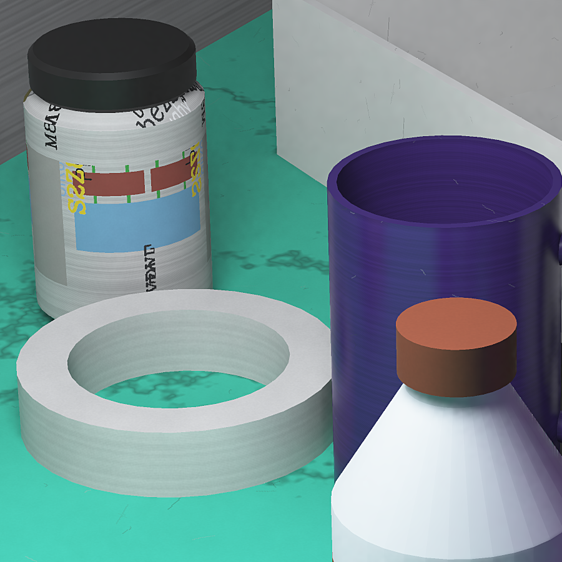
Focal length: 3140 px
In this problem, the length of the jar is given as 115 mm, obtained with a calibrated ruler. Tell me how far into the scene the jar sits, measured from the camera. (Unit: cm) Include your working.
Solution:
Real span ≈ 11.5 cm (given)
Edge pixels: (108, 18), (127, 294)
Apparent span = √((127 - 108)² + (294 - 18)²) = 277 px
Depth = focal length × real span / apparent span = 3140 × 11.5 / 277 = 130.4 cm
